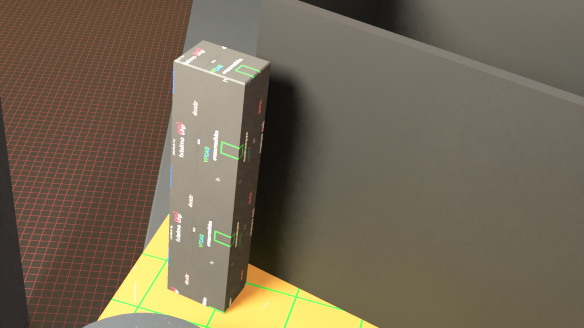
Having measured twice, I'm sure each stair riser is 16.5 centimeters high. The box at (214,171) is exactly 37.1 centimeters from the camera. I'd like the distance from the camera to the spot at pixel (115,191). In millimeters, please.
1618 millimeters
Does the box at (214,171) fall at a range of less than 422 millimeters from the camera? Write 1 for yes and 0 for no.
1
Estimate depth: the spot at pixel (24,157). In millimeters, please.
1675 millimeters
